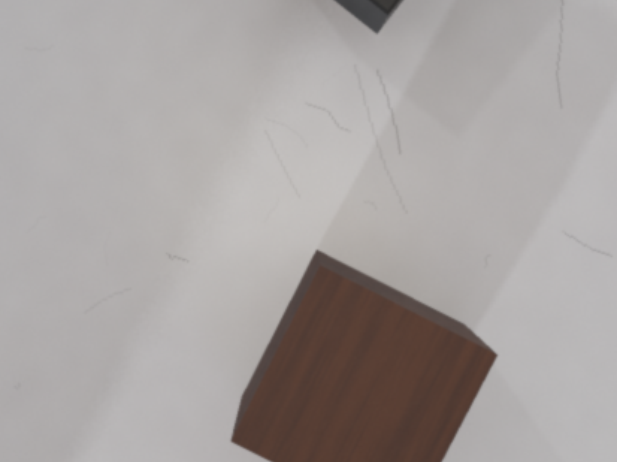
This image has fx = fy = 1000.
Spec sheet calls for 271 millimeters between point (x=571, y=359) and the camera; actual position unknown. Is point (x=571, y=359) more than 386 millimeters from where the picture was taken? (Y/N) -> N.
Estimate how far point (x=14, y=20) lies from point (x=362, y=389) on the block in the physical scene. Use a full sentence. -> The direct distance between point (x=362, y=389) on the block and point (x=14, y=20) works out to 153 millimeters.
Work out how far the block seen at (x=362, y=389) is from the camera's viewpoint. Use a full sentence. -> The distance between the lens and the block seen at (x=362, y=389) is 257 millimeters.
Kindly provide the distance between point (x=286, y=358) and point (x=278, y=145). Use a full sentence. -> A straight line from point (x=286, y=358) to point (x=278, y=145) would be 76 millimeters long.
